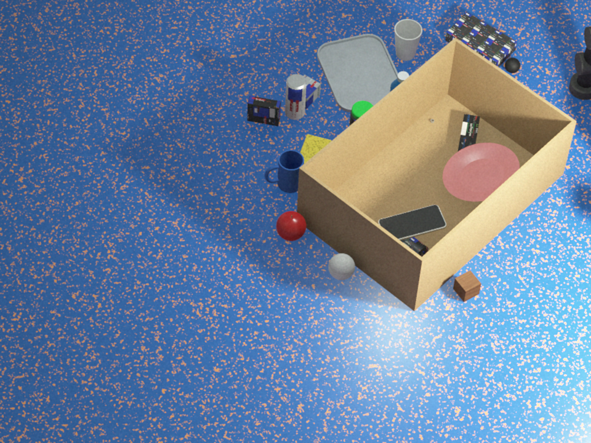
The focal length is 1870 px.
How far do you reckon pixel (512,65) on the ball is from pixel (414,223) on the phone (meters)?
Between pixel (512,65) on the ball and pixel (414,223) on the phone, the distance is 0.64 m.

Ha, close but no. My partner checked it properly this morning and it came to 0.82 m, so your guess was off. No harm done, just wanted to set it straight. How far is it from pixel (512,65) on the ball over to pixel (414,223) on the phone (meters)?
Measured in 3D, the distance from pixel (512,65) on the ball to pixel (414,223) on the phone is 0.82 m.

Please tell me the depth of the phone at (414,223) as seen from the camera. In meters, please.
The camera depth at the phone at (414,223) is 6.04 m.

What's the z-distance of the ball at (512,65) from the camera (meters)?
Relative to the camera, the ball at (512,65) sits at a depth of 6.52 m.

